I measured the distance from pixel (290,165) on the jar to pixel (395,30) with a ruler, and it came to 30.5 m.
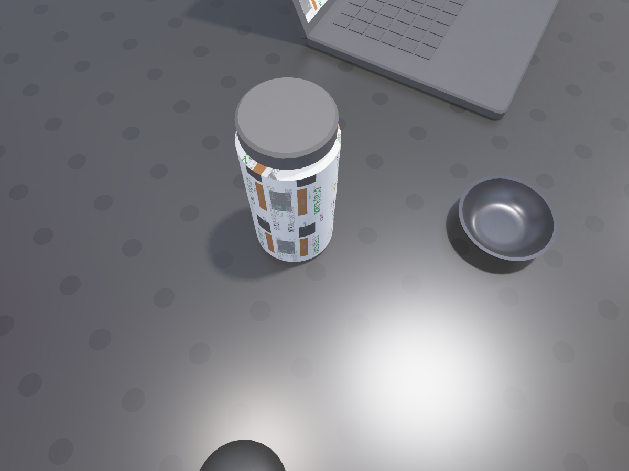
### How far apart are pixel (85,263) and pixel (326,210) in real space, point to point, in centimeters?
20.8 centimetres

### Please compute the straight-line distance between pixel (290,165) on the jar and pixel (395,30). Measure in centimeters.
That 30.5 m doesn't fit this picture. I'd estimate 30.5 centimetres.

